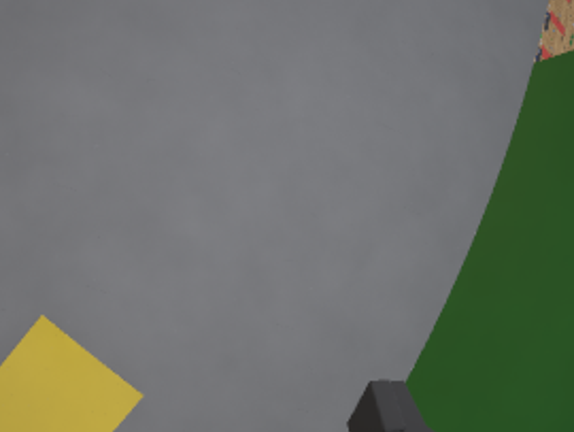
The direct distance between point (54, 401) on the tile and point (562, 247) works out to 690 millimetres.
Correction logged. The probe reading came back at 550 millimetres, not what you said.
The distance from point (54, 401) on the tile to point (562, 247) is 550 millimetres.
